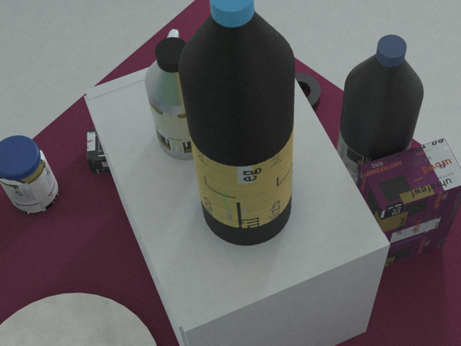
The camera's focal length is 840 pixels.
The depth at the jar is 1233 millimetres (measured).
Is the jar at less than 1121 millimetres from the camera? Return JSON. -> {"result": false}
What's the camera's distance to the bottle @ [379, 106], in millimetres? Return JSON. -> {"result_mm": 1069}
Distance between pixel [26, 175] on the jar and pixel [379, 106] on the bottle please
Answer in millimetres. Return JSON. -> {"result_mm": 528}
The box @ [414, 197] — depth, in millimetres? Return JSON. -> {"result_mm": 1104}
